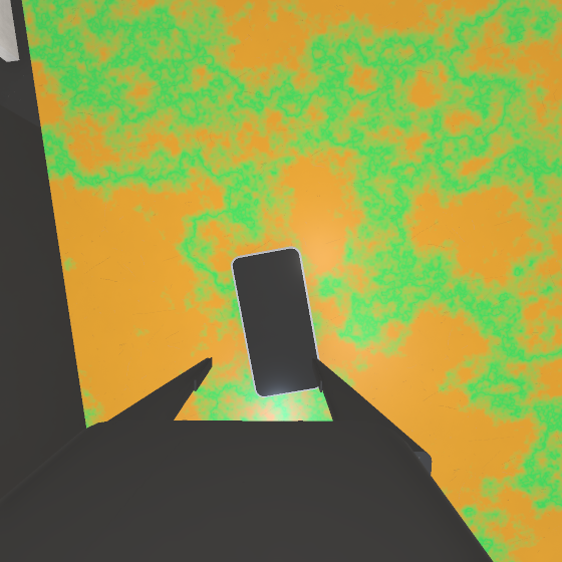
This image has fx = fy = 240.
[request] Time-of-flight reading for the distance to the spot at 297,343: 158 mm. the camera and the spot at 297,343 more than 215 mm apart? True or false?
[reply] false
